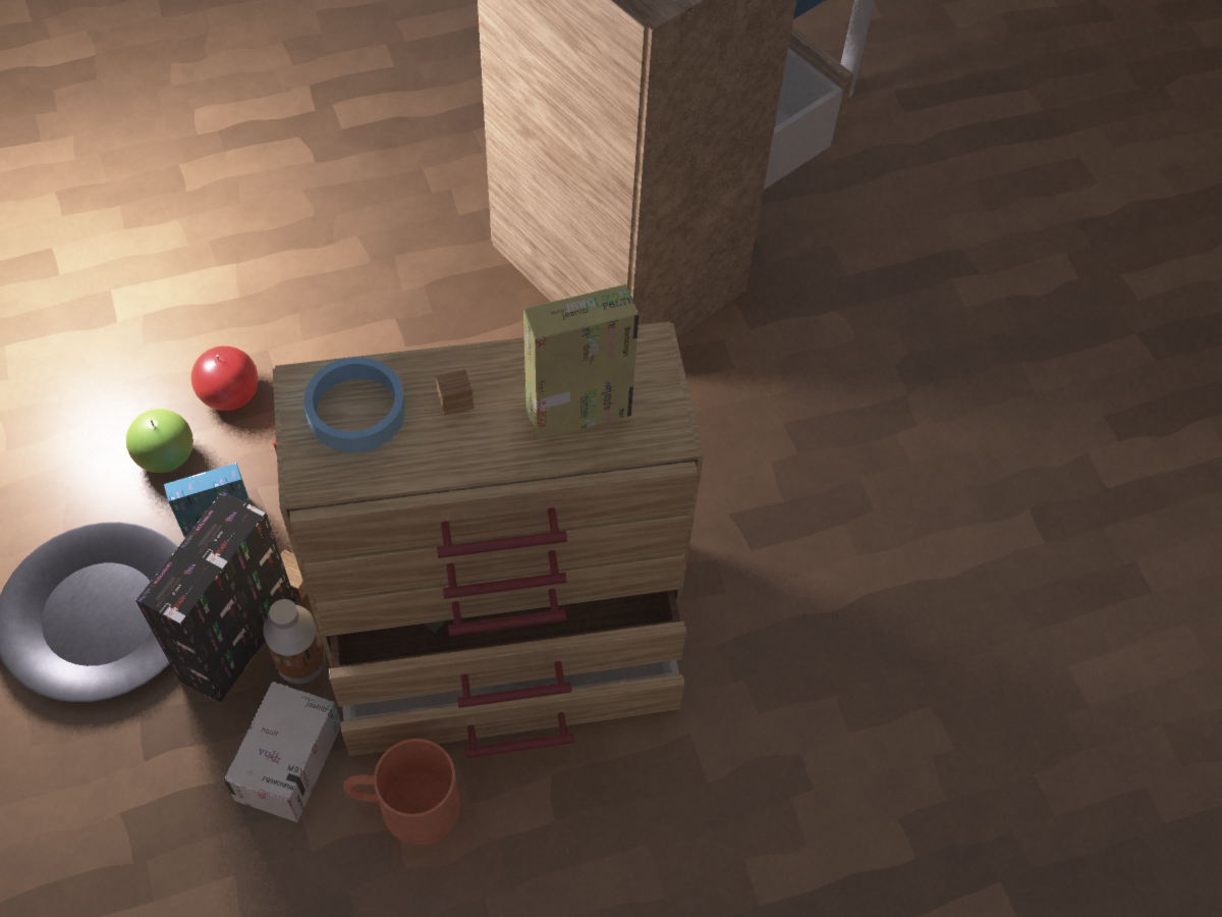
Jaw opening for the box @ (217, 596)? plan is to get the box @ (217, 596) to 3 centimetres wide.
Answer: 19 centimetres wide.
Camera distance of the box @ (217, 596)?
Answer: I'd estimate 154 centimetres.
